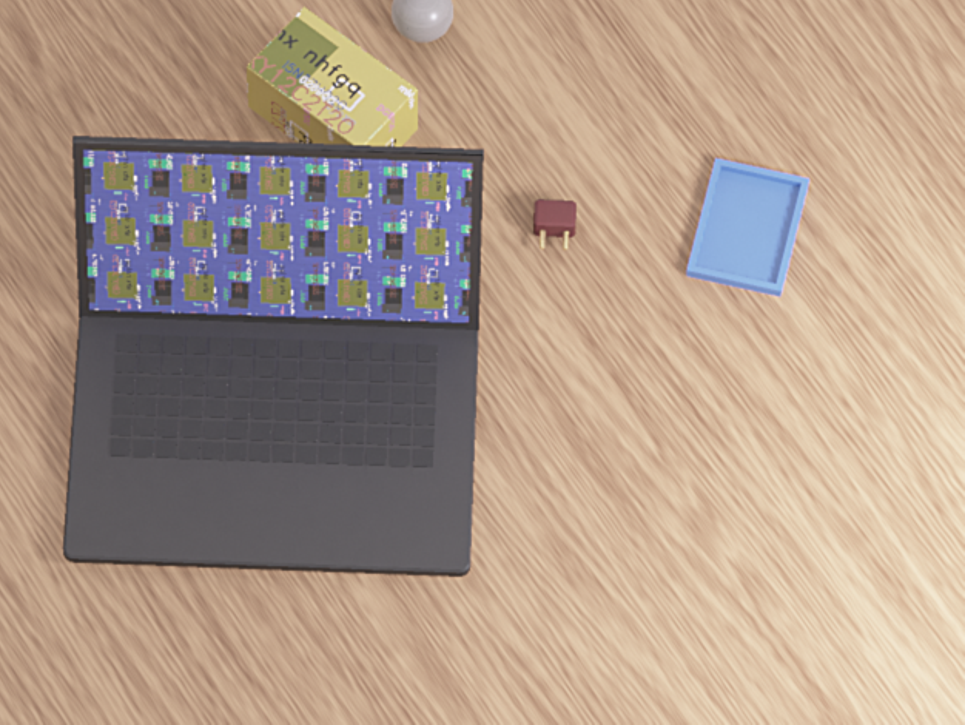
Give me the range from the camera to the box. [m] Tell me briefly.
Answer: Approximately 5.08 m.
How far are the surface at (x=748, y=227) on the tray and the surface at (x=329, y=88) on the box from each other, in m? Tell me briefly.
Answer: They're about 0.37 m apart.
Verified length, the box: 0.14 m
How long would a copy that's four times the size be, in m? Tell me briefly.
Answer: It works out to 0.56 m.
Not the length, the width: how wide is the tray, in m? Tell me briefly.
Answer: 0.08 m wide.
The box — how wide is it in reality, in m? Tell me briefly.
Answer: 0.09 m wide.
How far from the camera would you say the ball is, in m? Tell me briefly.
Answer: It's 5.19 m away.
